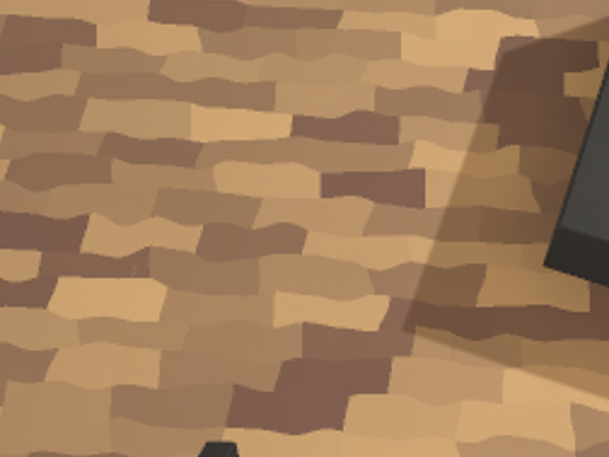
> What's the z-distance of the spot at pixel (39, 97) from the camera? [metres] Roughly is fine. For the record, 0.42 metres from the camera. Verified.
0.42 metres
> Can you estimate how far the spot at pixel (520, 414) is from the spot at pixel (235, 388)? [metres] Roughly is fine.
0.15 metres
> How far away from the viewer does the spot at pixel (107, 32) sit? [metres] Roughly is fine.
0.43 metres
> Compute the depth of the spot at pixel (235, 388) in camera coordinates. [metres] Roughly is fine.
0.33 metres
